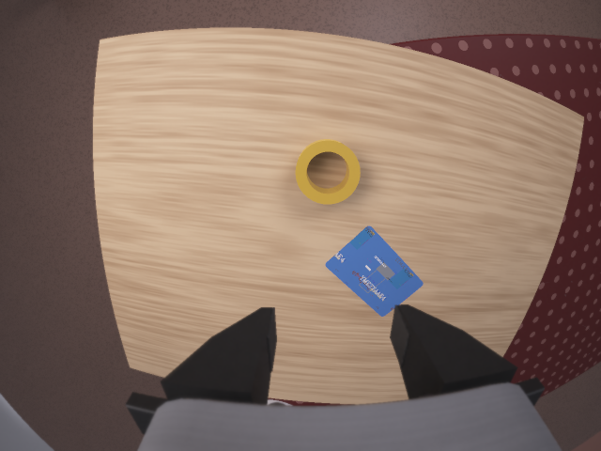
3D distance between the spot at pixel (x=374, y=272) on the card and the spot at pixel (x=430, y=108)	15 centimeters
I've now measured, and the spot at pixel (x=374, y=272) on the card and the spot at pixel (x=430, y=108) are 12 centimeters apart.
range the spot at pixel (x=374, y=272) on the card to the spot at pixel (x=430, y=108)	12 centimeters
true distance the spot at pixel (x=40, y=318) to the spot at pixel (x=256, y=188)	166 centimeters
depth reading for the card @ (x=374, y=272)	21 centimeters
